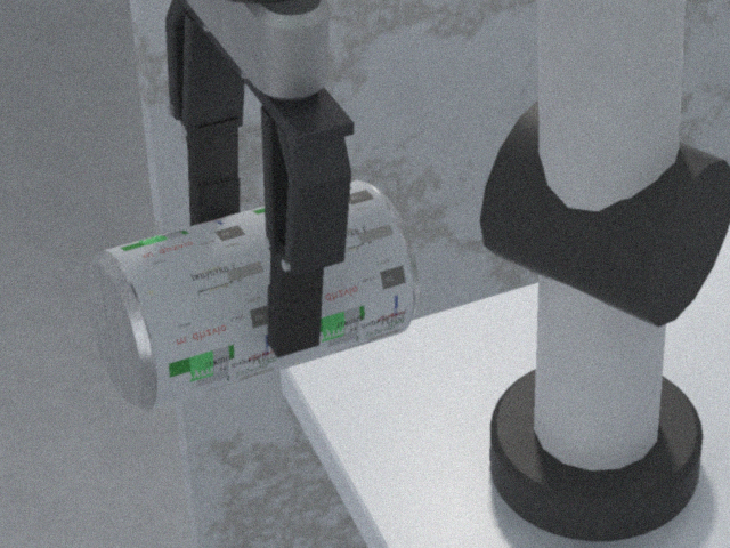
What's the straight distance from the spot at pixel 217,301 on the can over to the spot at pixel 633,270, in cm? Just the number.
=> 32.6
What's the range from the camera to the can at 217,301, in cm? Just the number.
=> 91
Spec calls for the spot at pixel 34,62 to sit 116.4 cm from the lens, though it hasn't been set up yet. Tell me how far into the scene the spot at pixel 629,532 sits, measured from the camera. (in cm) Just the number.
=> 130.5
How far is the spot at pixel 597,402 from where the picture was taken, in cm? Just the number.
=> 127
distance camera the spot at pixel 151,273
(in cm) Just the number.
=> 90.8
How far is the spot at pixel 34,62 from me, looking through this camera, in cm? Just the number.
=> 311.1
